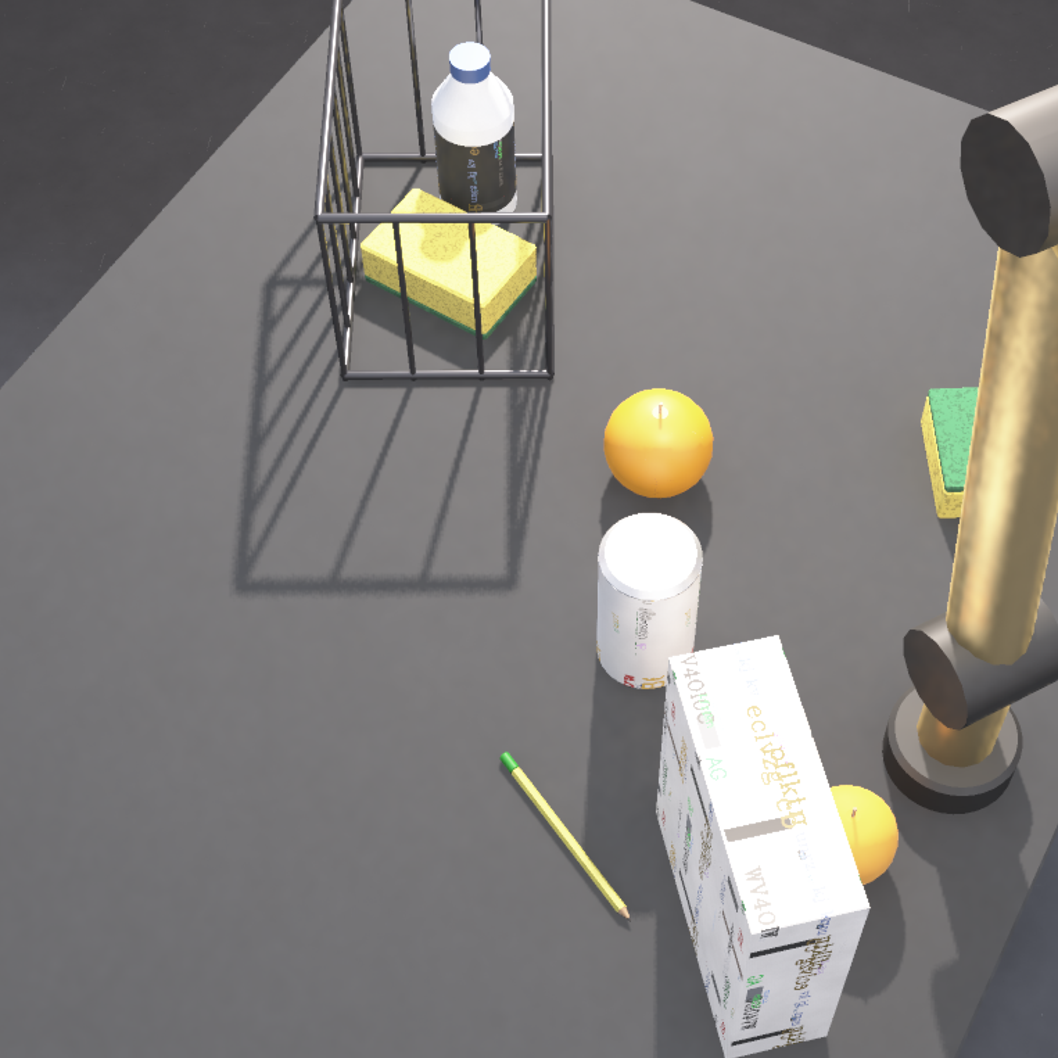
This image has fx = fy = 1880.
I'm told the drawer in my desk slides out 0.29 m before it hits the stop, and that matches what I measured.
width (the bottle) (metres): 0.06
